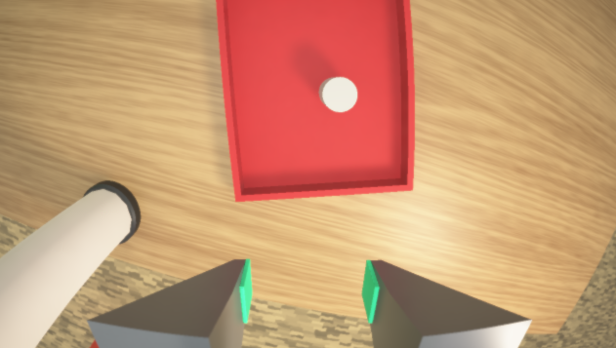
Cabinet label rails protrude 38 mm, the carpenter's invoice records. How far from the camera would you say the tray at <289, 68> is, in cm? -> It's roughly 37.4 cm from the lens.
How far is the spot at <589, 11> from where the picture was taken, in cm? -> Somewhere near 36.1 cm.
